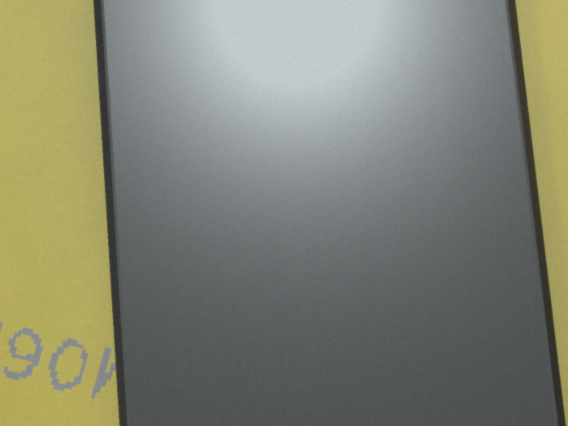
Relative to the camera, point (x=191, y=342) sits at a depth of 0.32 metres.
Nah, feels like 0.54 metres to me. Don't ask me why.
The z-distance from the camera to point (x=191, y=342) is 0.32 metres.
